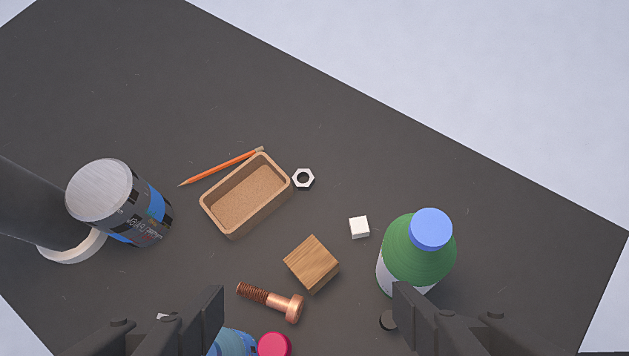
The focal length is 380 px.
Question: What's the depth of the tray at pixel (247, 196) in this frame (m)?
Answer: 0.497

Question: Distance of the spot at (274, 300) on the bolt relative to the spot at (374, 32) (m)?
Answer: 1.423

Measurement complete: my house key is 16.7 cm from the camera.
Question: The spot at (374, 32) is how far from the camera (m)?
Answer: 1.591

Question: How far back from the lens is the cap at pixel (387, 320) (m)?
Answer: 0.392

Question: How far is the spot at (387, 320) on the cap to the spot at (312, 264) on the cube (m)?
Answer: 0.096

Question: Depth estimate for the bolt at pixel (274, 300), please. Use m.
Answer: 0.418

